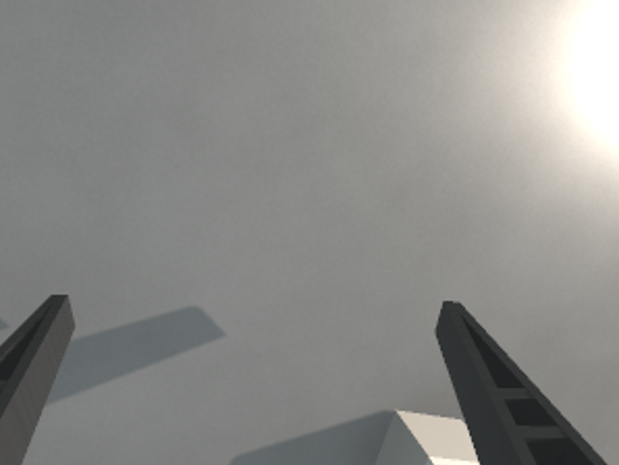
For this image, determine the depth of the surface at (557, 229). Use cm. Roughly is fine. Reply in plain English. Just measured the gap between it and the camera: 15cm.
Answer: From what you told me, 15cm.
